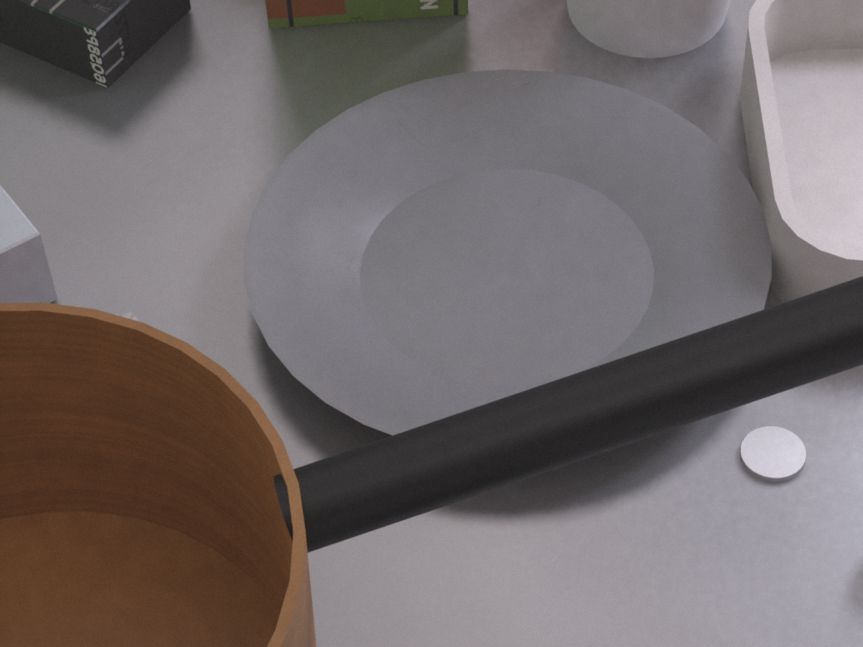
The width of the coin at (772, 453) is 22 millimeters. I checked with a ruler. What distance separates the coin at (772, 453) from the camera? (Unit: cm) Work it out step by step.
Real size = 2.2 cm (given)
Endpoints: (739, 453), (806, 453)
Size in the image = 806 - 739 = 67 px
Focal length ≈ 1960 px
Depth = focal length * real size / size in the image = 1960 * 2.2 / 67 = 64.4 cm
